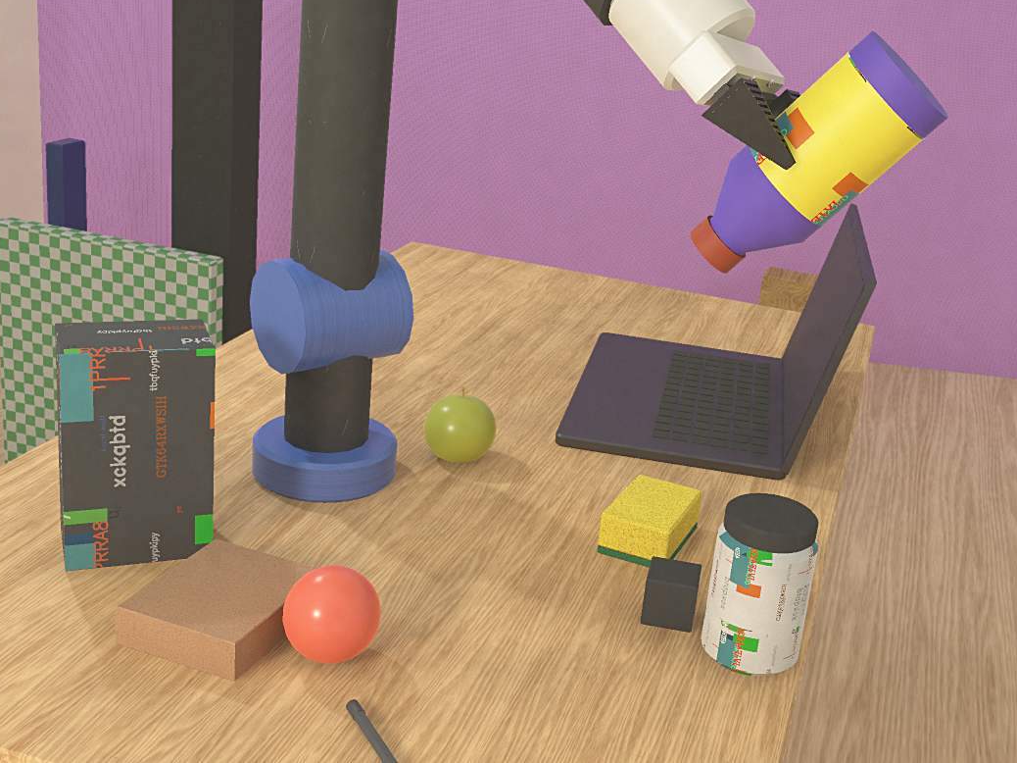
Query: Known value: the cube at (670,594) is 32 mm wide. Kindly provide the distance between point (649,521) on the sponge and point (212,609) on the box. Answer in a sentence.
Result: The vector from point (649,521) on the sponge to point (212,609) on the box has a length of 298 mm.
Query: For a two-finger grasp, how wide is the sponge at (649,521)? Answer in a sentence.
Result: In reality, the sponge at (649,521) is 66 mm wide.
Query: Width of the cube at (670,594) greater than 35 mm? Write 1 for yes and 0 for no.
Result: 0
